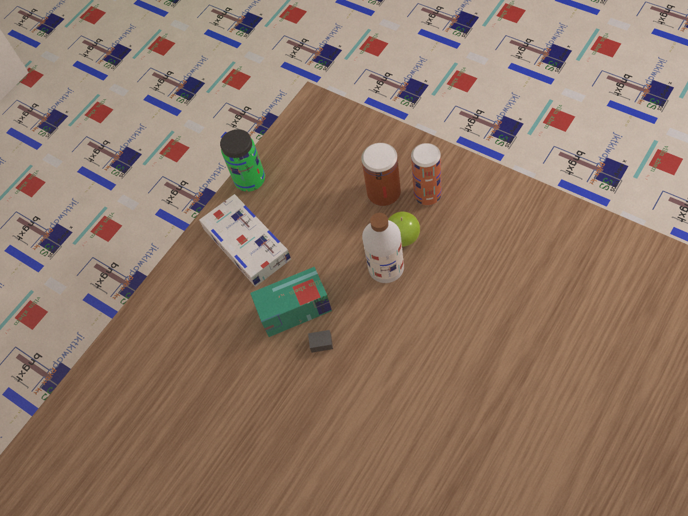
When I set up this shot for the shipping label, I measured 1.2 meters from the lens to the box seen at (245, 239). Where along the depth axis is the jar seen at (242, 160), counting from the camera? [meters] The depth at the jar seen at (242, 160) is 1.21 m.
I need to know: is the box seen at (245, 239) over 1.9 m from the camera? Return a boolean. False
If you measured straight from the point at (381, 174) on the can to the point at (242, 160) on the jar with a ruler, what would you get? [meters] From the point at (381, 174) on the can to the point at (242, 160) on the jar it is 0.22 m.
